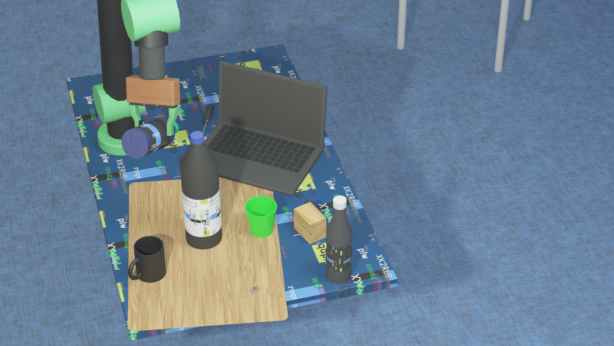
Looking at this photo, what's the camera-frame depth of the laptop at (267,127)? Approx. 3.51 m
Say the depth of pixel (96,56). Approx. 4.96 m
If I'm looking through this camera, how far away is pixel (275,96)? Approx. 3.45 m
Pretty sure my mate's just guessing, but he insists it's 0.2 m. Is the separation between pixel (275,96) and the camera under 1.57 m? No
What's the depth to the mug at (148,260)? Approx. 3.05 m
